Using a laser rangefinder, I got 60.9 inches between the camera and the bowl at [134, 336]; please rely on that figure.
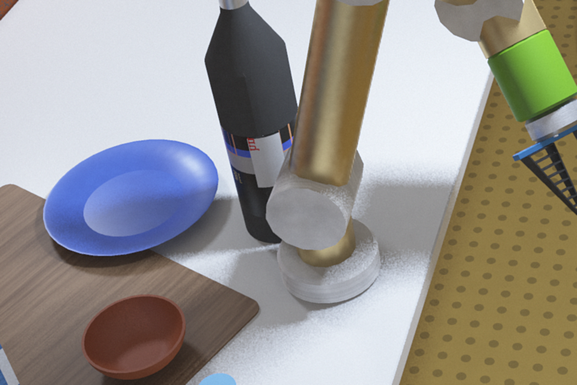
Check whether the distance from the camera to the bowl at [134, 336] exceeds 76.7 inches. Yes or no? no
